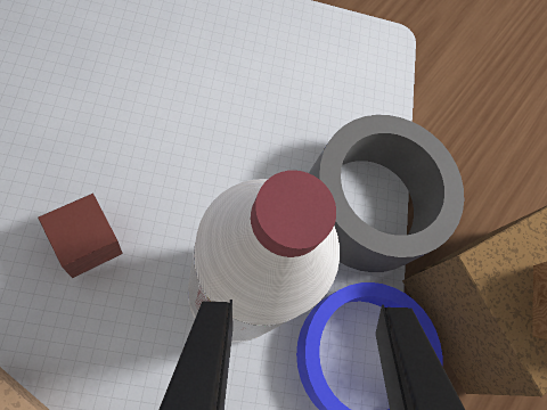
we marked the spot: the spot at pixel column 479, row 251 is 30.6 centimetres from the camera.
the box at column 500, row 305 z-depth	29.6 centimetres
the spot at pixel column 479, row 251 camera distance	30.6 centimetres
